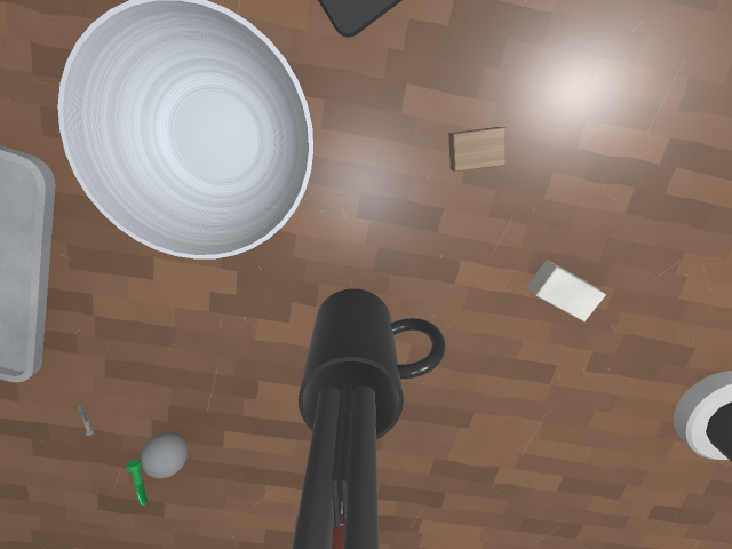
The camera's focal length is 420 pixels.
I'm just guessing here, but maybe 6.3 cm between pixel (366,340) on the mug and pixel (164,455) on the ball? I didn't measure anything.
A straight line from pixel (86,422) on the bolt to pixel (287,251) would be 26.1 cm long.
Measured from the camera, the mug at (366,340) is 27.9 cm away.
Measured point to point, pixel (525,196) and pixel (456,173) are 5.9 cm apart.
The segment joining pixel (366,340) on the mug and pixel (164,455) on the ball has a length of 23.8 cm.
